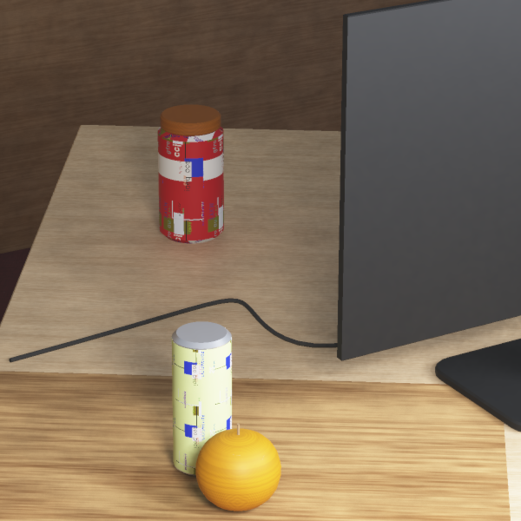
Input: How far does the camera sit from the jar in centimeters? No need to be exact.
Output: 250
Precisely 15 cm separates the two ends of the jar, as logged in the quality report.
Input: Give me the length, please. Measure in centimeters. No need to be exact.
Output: 15
